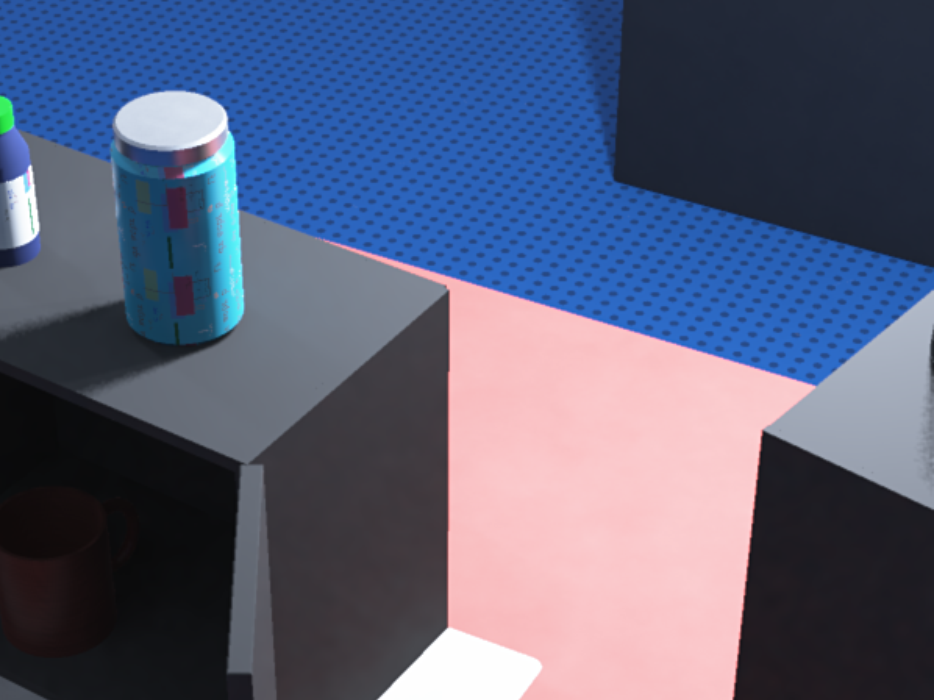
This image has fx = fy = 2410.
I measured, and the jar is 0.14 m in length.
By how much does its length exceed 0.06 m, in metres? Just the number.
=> 0.08
